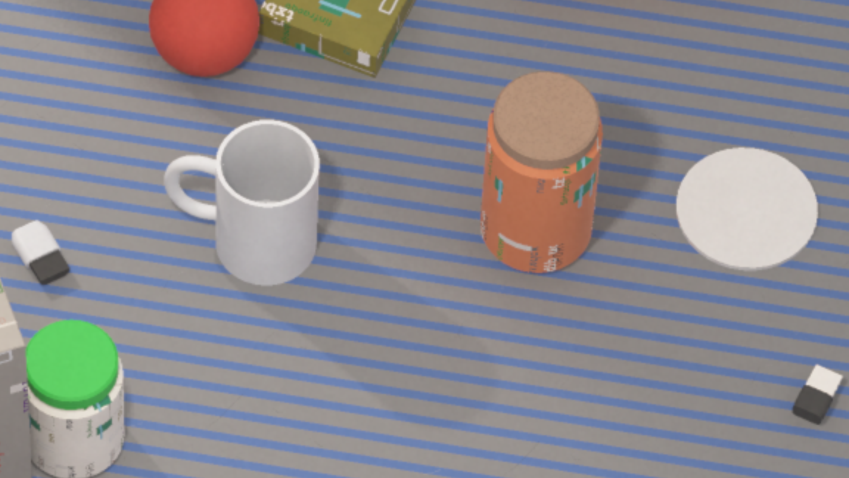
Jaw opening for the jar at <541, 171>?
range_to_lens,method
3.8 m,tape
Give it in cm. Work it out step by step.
Depth = 380.0 cm (given)
Endpoints: (485, 166), (597, 177)
Span in the image = sqrt((597 - 485)^2 + (177 - 166)^2) = 113 px
Focal length ≈ 5730 px
Actual span = depth * span in the image / focal length = 380.0 * 113 / 5730 = 7.5 cm
